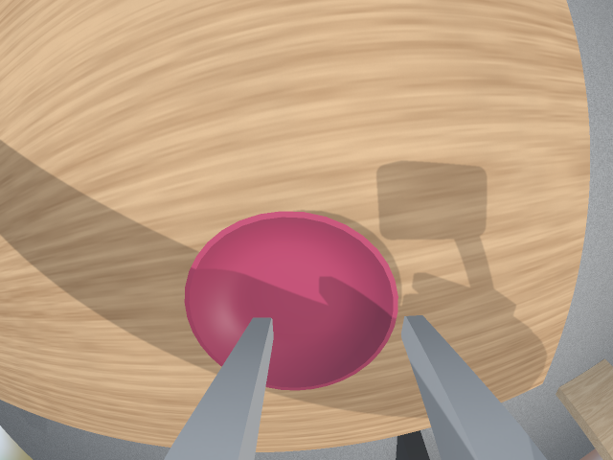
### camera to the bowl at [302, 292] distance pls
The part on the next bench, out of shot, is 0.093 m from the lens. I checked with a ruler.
I'd say 0.175 m.

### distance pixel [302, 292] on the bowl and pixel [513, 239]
It comes to 0.151 m.

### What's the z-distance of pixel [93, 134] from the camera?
Approximately 0.147 m.

